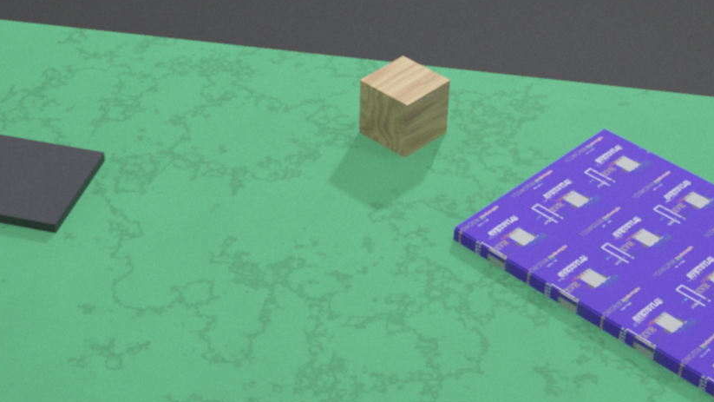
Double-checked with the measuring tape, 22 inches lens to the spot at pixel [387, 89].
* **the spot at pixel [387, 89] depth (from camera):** 22 inches
